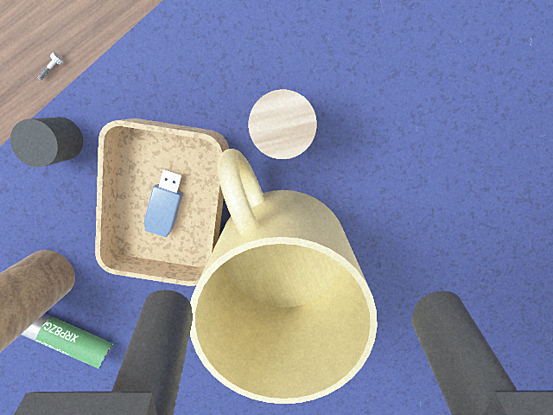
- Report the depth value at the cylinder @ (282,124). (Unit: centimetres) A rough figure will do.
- 18 cm
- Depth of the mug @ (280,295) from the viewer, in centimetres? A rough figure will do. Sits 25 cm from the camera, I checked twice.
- 25 cm
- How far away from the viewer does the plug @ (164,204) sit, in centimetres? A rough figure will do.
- 23 cm
